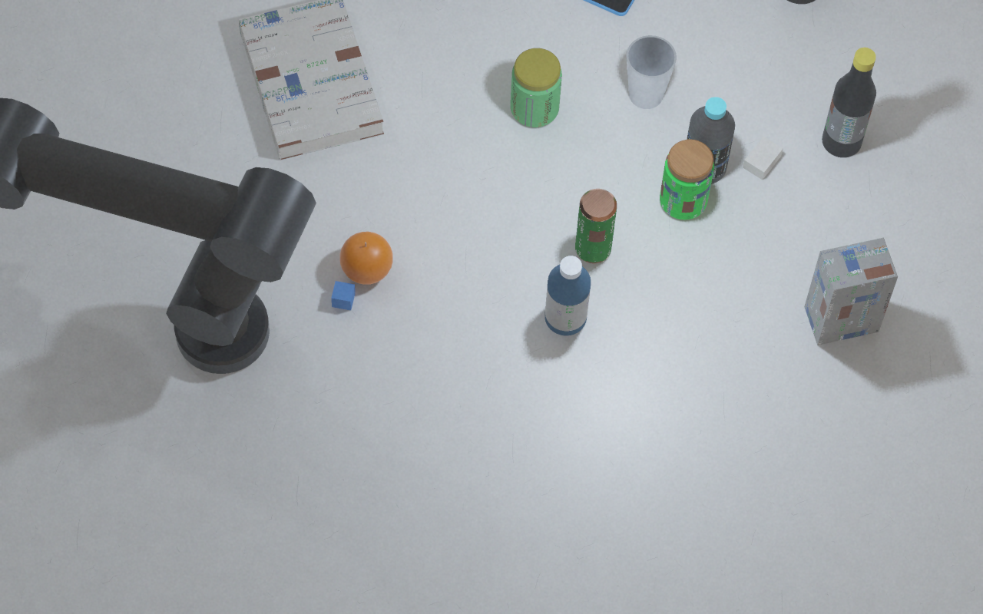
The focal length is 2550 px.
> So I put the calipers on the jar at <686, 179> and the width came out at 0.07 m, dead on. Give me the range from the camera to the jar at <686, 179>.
3.68 m
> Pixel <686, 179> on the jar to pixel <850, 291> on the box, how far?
0.3 m
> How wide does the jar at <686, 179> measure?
0.07 m
